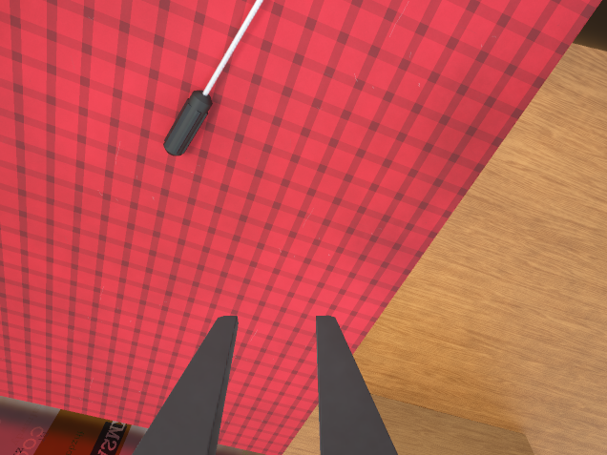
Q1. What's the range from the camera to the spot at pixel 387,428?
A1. Approximately 1355 millimeters.

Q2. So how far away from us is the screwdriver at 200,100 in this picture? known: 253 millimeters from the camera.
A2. 253 millimeters.

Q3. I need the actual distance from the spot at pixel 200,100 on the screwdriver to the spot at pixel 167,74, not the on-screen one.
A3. Approximately 32 millimeters.

